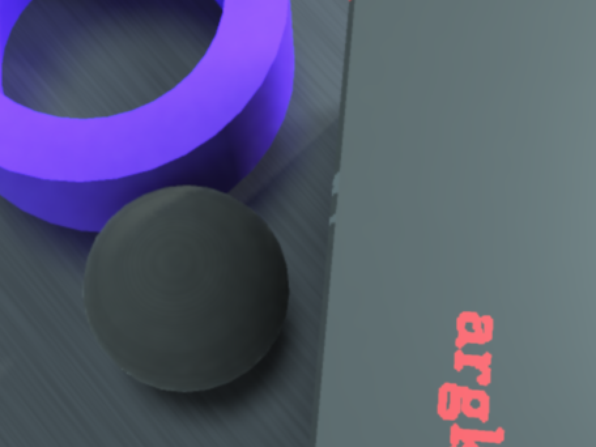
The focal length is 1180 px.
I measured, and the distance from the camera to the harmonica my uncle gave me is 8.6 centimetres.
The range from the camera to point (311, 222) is 36.3 centimetres.
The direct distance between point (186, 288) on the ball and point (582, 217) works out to 16.3 centimetres.
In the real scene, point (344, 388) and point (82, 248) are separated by 22.8 centimetres, point to point.
